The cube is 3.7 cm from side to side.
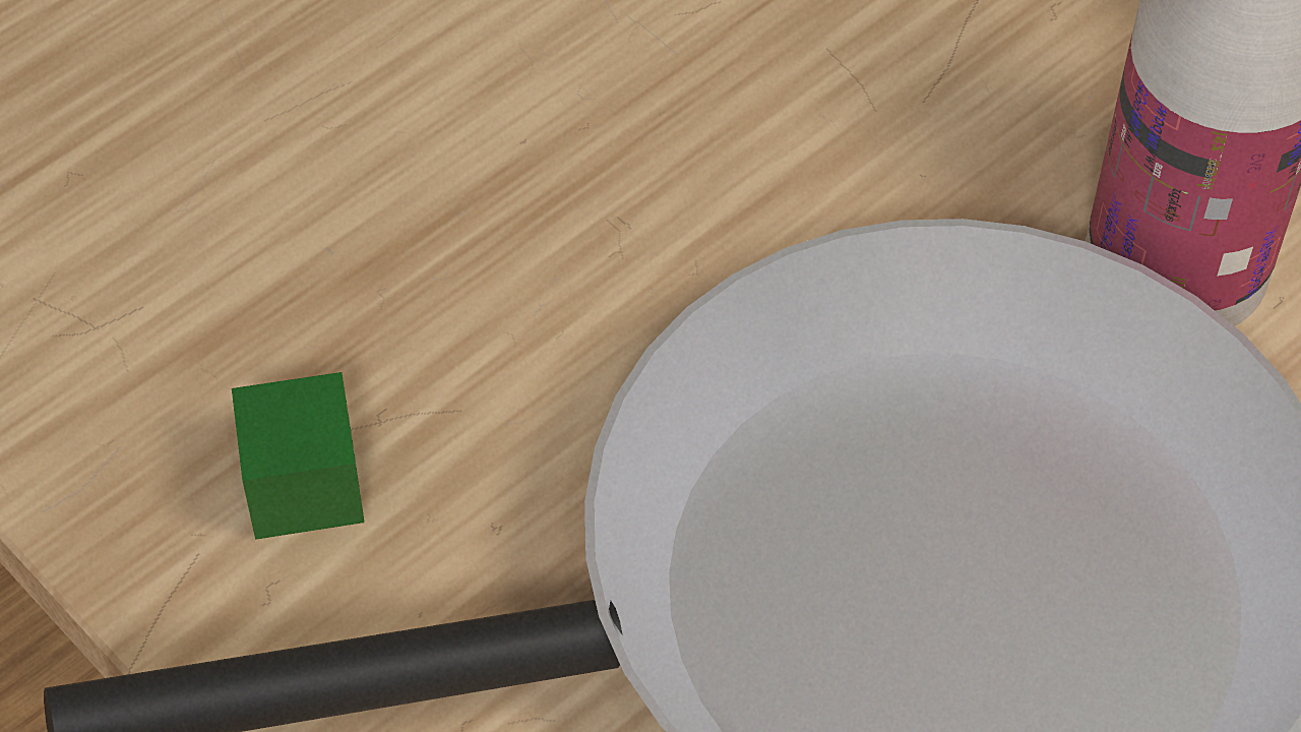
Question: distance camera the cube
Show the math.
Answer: True size ≈ 3.7 cm (as stated)
Edge pixels: (240, 464), (353, 447)
Size in pixels = sqrt((353 - 240)^2 + (464 - 447)^2) = 114 px
Focal length ≈ 2690 px
Depth = focal length * true size / size in pixels = 2690 * 3.7 / 114 = 87.3 cm
